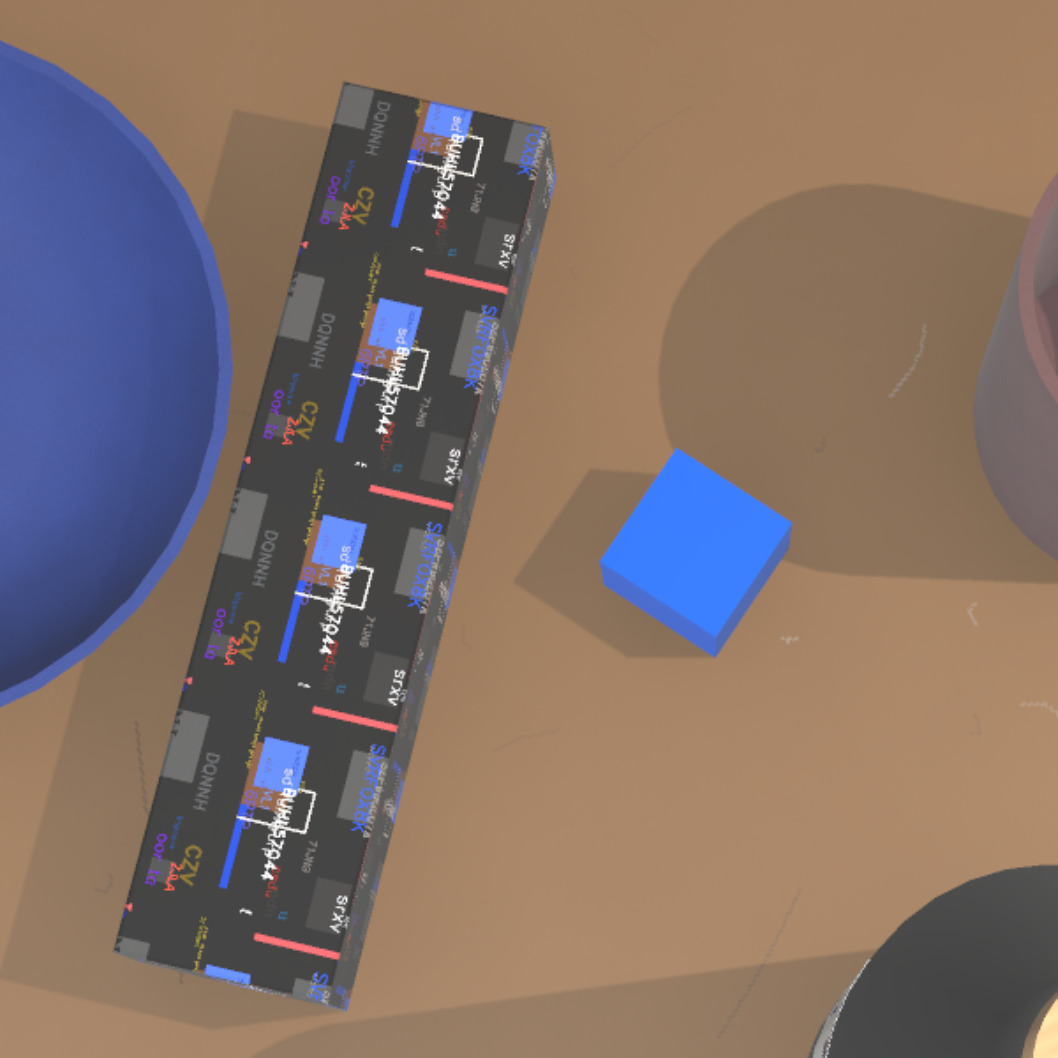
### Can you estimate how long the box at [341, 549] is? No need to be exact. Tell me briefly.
Estimated 8in.

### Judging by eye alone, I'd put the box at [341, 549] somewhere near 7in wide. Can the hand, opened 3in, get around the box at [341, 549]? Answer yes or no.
Yes.

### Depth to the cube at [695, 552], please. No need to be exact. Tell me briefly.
29in from the camera.

